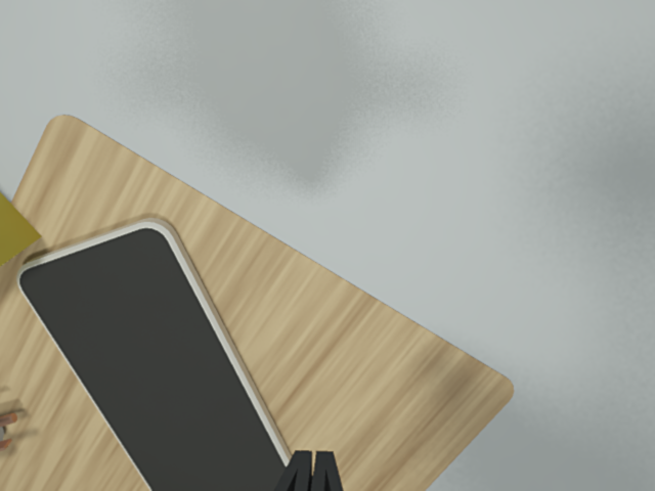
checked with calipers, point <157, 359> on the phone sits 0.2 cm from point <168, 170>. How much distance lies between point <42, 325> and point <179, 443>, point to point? 8.5 cm
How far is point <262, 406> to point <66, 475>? 11.7 cm
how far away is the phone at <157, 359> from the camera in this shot 26.8 cm
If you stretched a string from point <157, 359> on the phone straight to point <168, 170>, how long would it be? Roughly 8.8 cm. The 0.2 cm figure must have the wrong number or unit.
